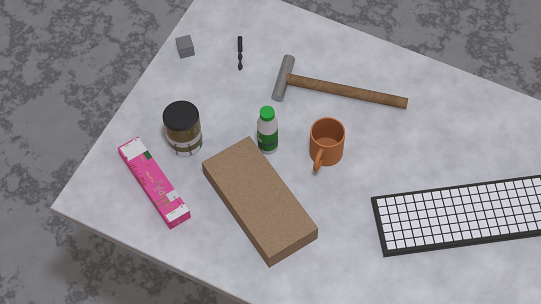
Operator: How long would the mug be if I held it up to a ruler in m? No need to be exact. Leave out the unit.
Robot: 0.1
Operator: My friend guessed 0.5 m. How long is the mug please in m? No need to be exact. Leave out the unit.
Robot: 0.1
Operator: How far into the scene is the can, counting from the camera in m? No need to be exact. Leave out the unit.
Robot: 1.8
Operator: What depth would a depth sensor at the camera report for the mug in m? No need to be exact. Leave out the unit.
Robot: 1.9
